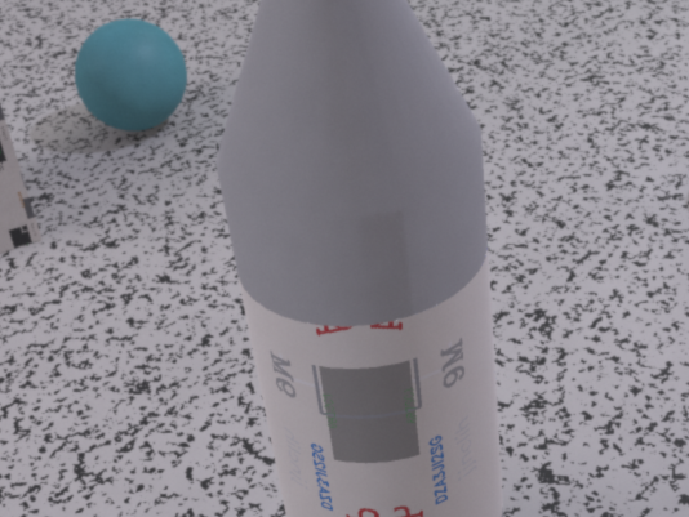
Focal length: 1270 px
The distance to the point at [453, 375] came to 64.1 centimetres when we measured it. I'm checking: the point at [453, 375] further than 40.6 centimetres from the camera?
Yes
